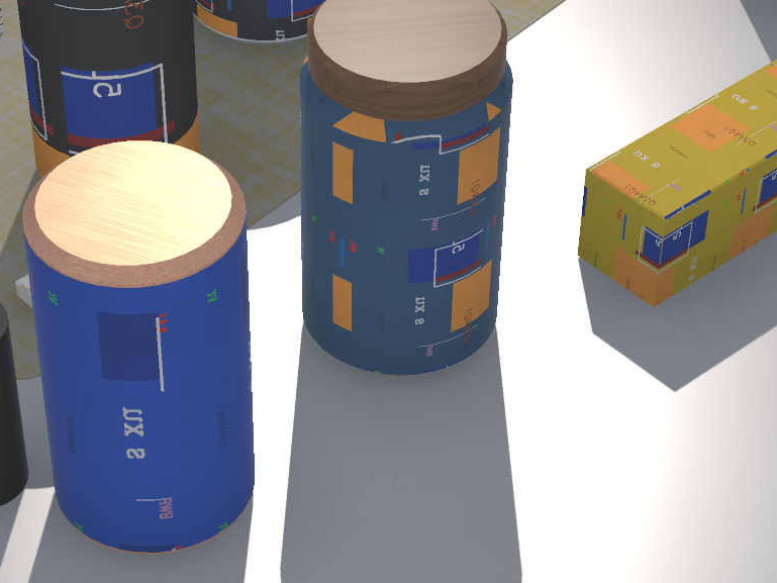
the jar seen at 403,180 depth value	72.2 centimetres
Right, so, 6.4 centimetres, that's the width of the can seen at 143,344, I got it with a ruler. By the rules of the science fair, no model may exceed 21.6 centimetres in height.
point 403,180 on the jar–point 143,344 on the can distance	11.2 centimetres
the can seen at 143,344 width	6.4 centimetres
